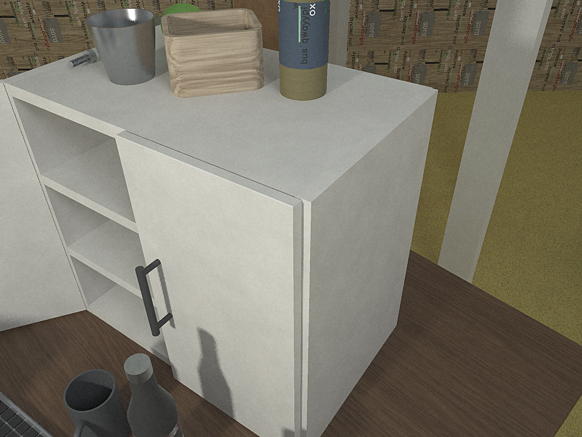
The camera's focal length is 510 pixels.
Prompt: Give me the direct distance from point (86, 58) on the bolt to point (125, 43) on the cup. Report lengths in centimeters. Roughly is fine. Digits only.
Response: 13

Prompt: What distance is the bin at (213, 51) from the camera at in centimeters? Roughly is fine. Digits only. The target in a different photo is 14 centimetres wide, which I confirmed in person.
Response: 61

